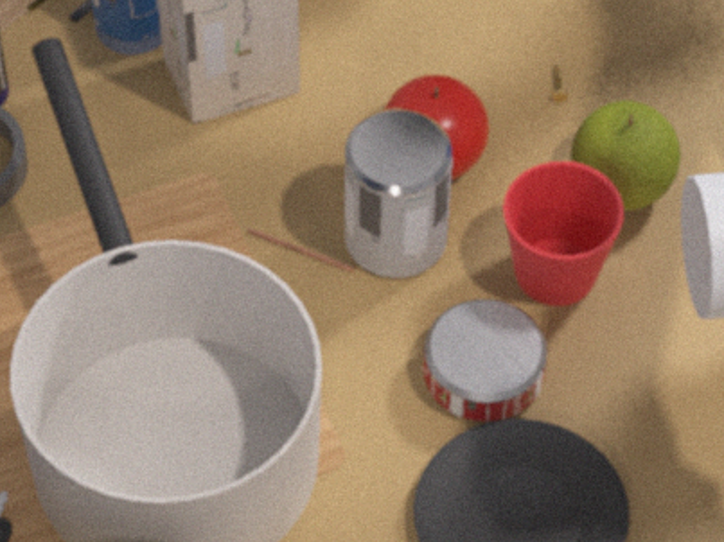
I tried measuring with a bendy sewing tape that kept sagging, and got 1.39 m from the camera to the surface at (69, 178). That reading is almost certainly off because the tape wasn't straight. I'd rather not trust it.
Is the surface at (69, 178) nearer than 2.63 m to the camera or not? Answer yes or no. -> Yes
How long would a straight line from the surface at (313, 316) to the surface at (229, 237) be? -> 0.09 m
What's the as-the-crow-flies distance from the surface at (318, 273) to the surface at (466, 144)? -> 0.14 m
